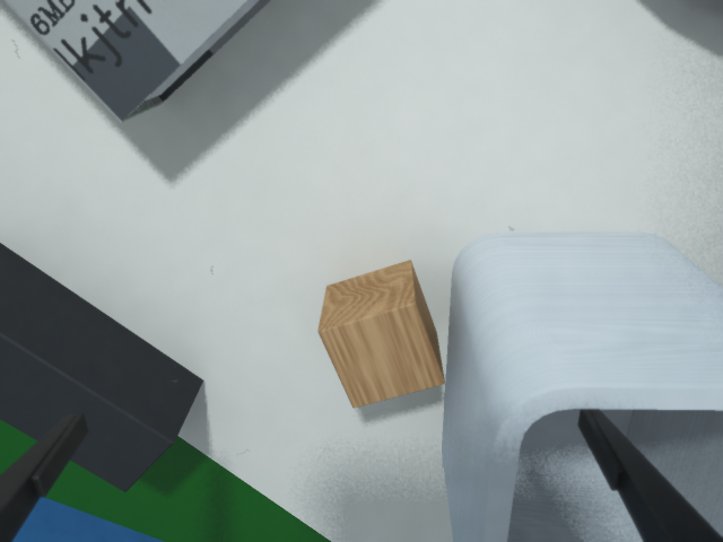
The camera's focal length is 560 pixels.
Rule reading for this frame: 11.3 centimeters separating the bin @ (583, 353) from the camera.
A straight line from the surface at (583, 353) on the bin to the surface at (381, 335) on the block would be 5.9 centimeters long.
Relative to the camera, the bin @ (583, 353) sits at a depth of 11.3 centimeters.
